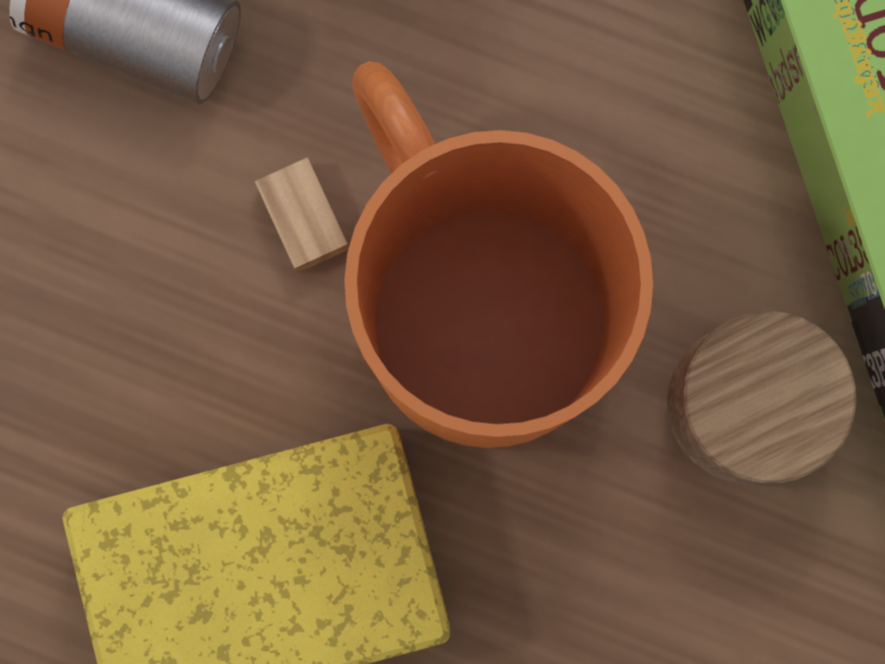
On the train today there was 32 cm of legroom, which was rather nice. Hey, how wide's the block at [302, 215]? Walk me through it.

Depth ≈ 50.6 cm
Opposite edges: (275, 227), (328, 203)
Apparent span = √((328 − 275)² + (227 − 203)²) = 58 px
Focal length ≈ 1670 px
Real span = depth × apparent span / focal length = 50.6 × 58 / 1670 = 1.8 cm
